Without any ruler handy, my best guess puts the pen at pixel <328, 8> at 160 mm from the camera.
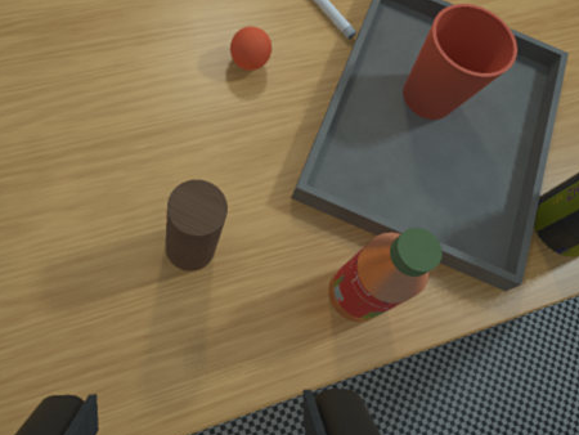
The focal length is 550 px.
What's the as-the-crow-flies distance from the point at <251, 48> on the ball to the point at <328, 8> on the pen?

My estimate is 119 mm.

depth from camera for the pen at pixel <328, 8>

572 mm or so.

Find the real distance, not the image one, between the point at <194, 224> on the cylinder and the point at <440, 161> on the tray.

It's about 275 mm.

